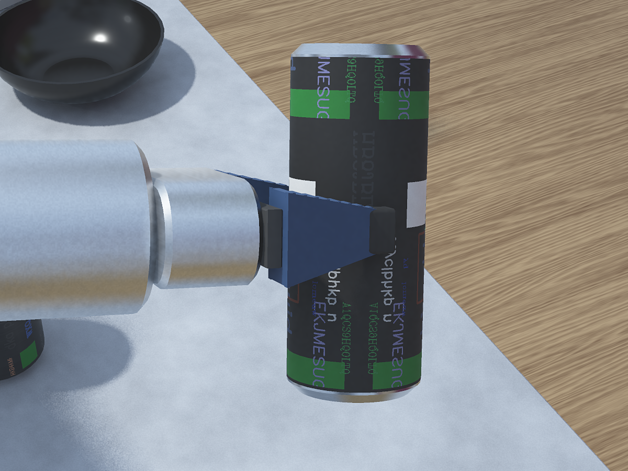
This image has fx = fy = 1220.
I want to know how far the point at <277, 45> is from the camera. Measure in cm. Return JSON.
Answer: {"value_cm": 269.1}
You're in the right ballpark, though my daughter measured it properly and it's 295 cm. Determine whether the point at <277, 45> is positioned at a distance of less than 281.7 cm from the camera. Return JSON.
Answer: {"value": false}
